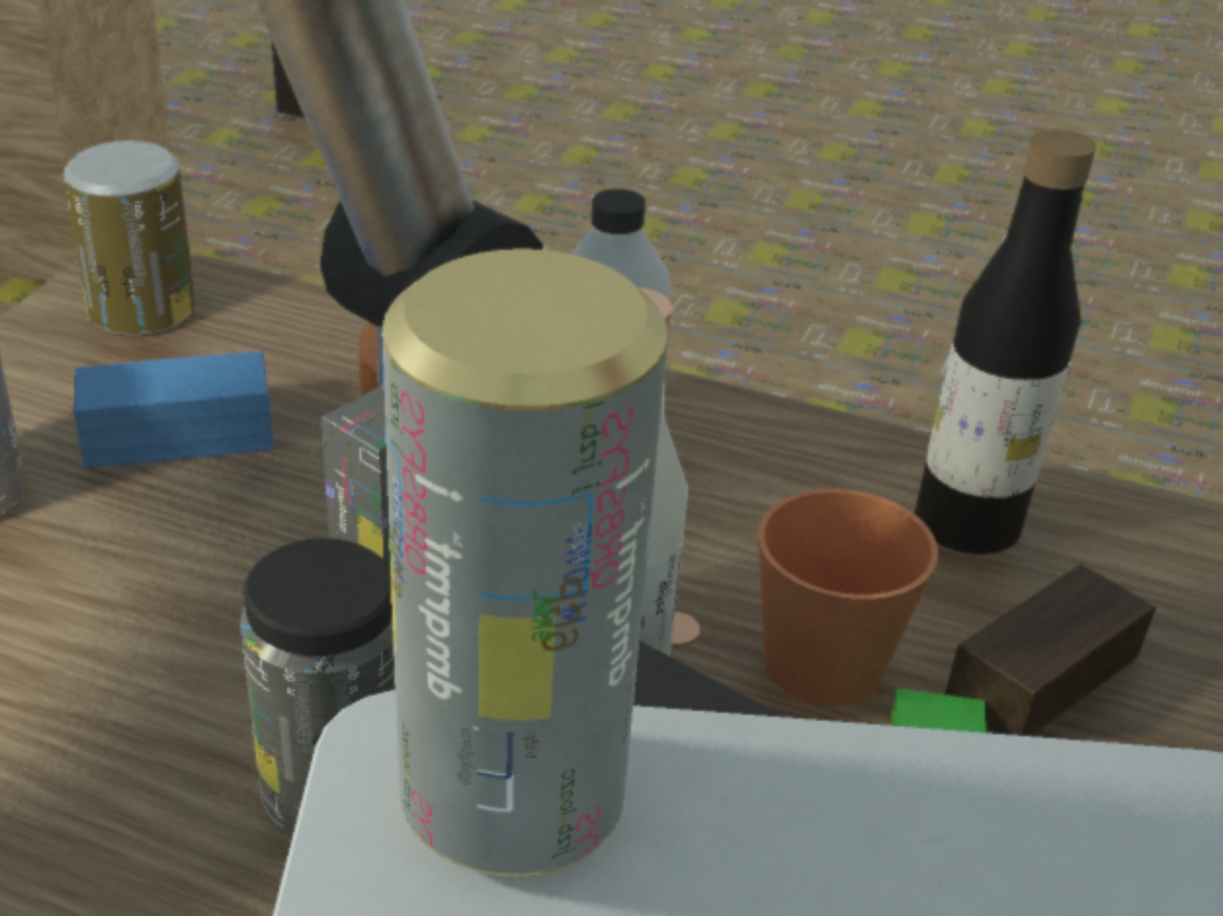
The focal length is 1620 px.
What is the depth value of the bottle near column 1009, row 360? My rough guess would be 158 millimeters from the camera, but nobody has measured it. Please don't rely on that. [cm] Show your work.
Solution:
True size ≈ 5.8 cm
Edges: (955, 326), (1069, 354)
Size in pixels = sqrt((1069 - 955)^2 + (354 - 326)^2) = 117 px
Distance = focal length * true size / size in pixels = 1620 * 5.8 / 117 = 80.3 cm
